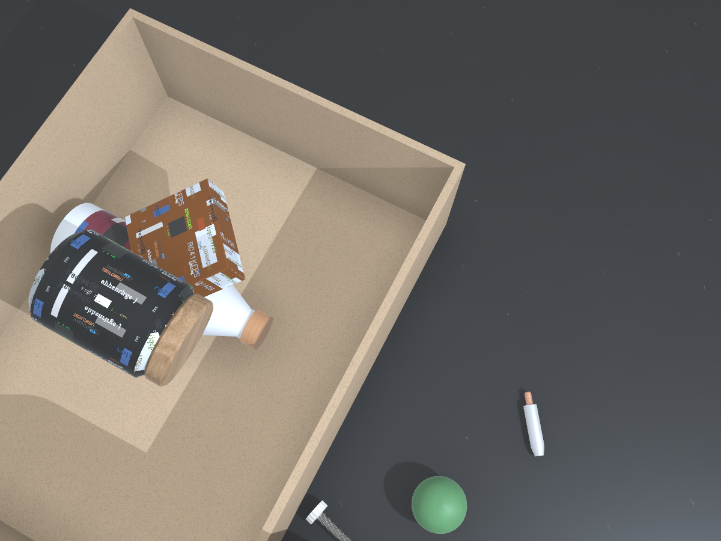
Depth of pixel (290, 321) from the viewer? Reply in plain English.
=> It's 0.621 m away.
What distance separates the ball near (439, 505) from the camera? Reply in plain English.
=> 0.537 m or so.
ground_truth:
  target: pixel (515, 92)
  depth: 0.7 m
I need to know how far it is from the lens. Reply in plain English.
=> 0.7 m, going by the figure you gave.
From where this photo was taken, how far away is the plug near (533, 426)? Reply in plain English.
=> It's 0.588 m away.
